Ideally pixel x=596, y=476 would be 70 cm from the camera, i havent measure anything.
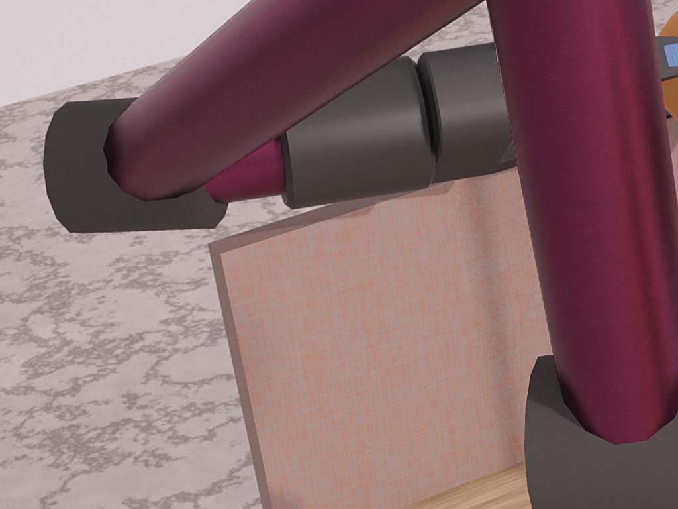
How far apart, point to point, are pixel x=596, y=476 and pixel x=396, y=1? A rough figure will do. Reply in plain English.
They're about 19 cm apart.
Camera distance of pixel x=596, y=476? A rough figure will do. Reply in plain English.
65 cm.
